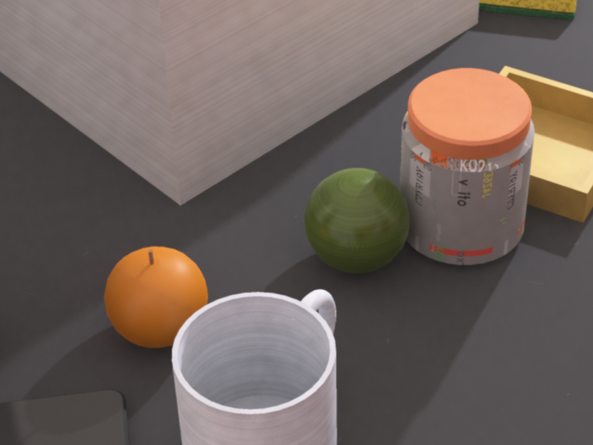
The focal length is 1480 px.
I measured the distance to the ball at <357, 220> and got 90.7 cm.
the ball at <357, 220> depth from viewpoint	90.7 cm
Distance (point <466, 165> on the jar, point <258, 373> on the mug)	17.8 cm
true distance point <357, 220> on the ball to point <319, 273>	6.2 cm
